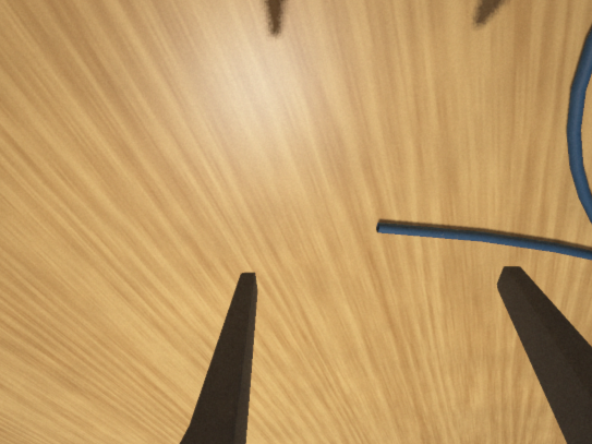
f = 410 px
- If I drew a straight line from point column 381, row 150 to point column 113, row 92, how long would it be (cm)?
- 12.8 centimetres
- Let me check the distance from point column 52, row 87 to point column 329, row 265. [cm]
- 17.5 centimetres
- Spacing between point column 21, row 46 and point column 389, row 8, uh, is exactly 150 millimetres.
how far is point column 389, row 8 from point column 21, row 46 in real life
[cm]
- 15 centimetres
